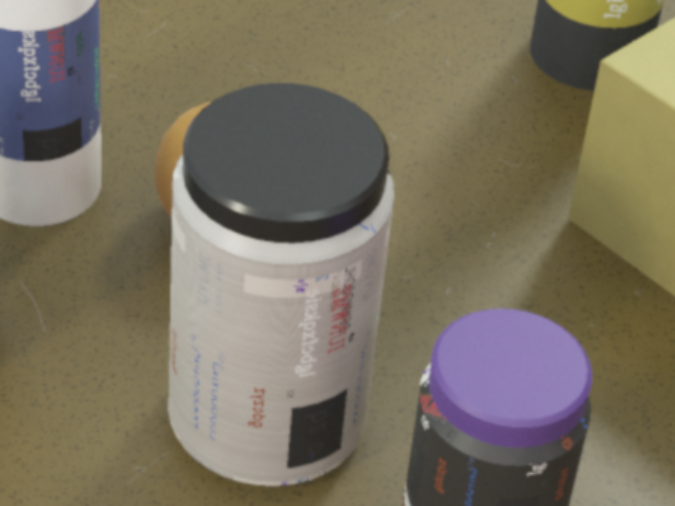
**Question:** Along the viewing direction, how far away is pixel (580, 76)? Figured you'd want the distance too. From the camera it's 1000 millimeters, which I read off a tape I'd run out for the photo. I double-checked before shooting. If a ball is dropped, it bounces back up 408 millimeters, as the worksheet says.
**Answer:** 1000 millimeters

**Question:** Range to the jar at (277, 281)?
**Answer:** about 723 millimeters

